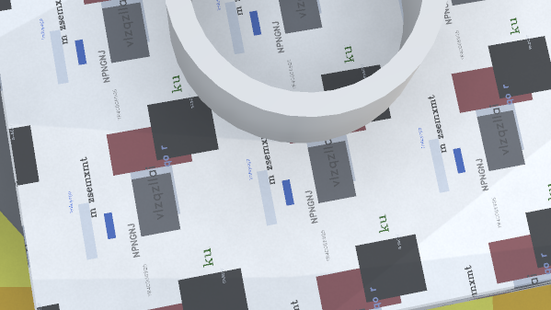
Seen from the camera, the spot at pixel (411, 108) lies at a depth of 0.462 meters.
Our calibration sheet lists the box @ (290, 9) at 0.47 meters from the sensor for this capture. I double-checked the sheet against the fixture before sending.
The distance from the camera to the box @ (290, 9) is 0.47 meters.
